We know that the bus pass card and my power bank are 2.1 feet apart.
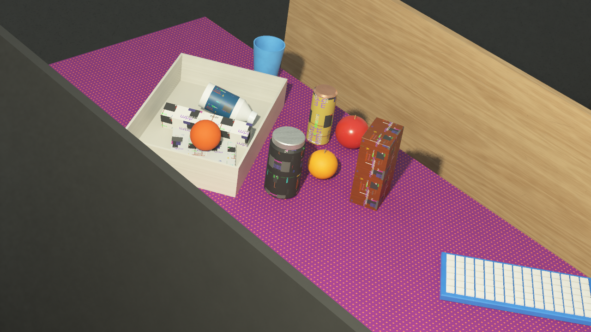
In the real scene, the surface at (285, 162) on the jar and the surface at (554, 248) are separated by 2.7 feet, point to point.
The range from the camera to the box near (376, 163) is 7.2 feet.
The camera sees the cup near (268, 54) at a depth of 8.3 feet.
